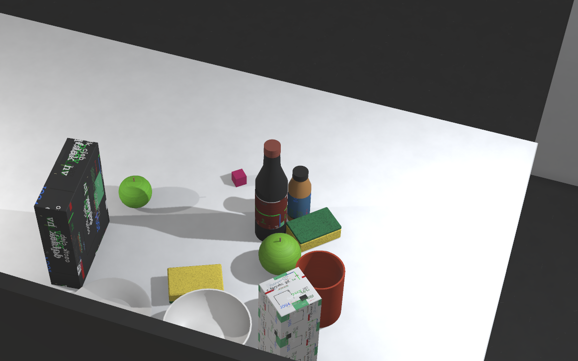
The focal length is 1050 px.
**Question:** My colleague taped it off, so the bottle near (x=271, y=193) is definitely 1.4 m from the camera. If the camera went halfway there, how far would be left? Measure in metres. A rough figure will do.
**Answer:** 0.7 m.

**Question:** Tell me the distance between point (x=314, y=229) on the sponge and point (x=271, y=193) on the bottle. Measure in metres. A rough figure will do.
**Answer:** 0.1 m.

